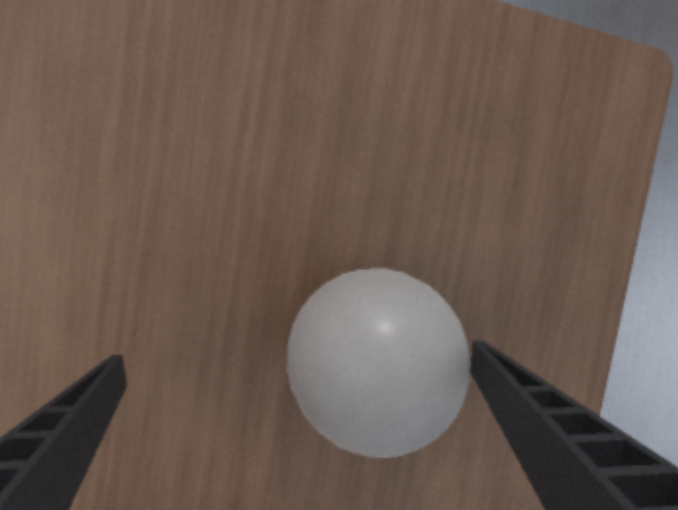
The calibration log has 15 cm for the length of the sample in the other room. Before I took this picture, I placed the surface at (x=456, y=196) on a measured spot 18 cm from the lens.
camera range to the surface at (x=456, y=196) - 18 cm
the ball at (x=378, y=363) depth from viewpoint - 12 cm
